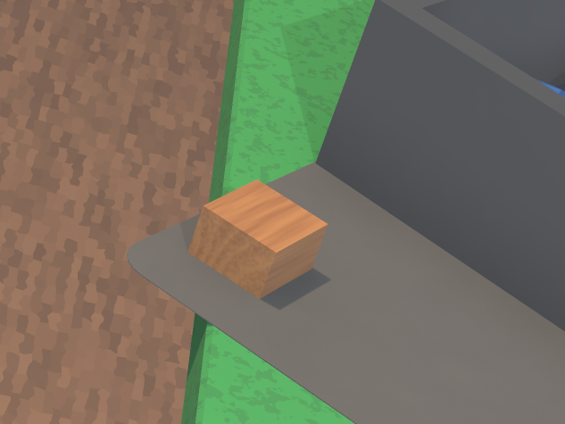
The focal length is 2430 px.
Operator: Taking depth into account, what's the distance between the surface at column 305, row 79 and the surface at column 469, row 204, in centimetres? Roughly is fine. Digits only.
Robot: 13
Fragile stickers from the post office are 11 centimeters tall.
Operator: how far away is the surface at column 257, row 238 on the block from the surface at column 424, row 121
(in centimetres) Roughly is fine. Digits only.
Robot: 10
